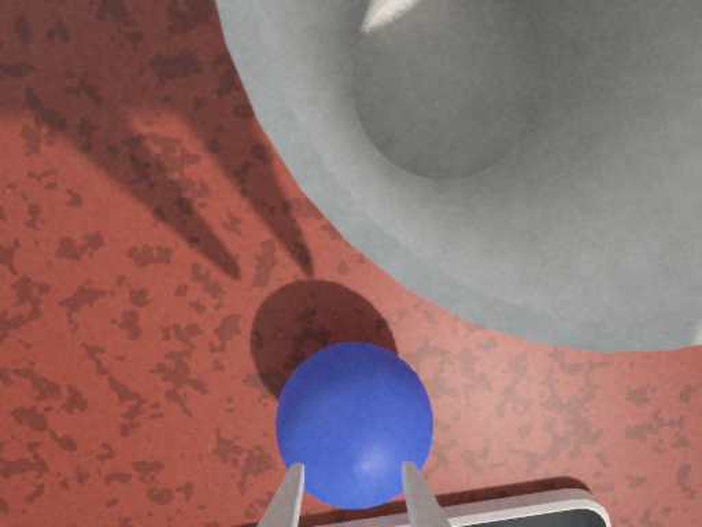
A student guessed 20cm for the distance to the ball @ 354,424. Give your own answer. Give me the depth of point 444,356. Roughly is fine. 14cm
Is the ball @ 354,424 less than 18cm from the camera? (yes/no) Yes
